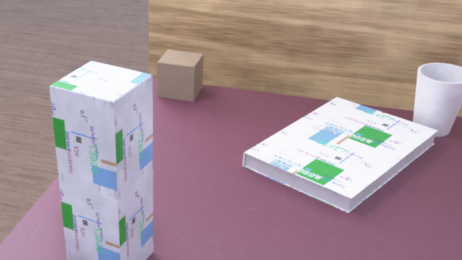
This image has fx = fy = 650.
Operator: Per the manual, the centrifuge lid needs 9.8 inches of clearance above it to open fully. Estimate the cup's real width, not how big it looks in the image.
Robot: 2.5 inches
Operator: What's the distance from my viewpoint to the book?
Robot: 33.2 inches from the camera.
